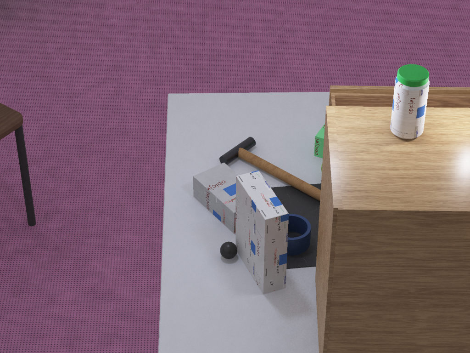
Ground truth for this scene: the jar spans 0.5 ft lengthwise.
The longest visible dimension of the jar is 0.5 ft.
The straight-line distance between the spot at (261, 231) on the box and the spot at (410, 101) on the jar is 1.7 ft.
